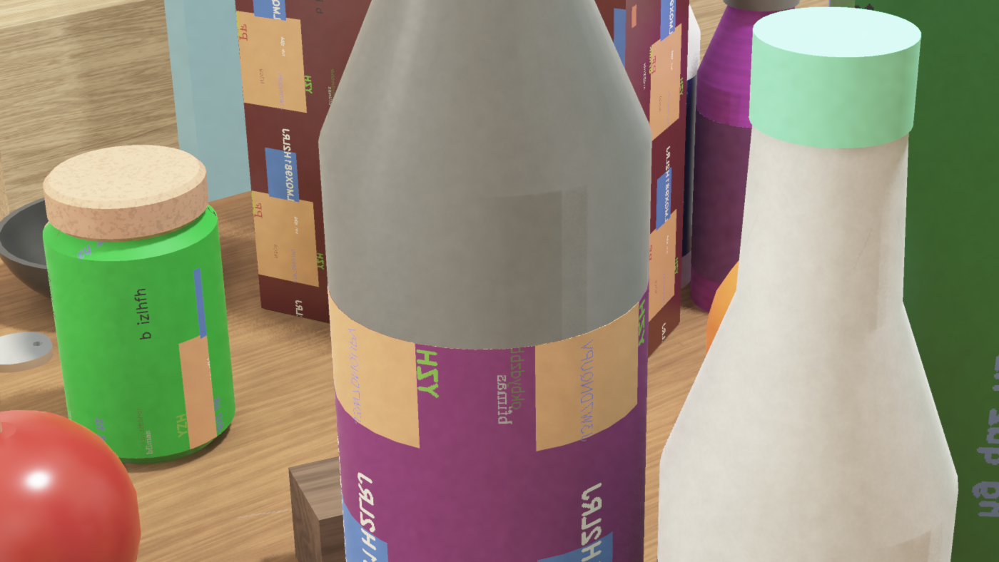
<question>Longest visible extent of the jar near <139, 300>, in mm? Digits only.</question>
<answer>113</answer>
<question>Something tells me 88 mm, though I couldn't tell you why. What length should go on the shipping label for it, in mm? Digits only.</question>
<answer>113</answer>
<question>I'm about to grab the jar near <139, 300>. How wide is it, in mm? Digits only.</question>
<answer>59</answer>
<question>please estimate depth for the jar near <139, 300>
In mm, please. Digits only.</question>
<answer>598</answer>
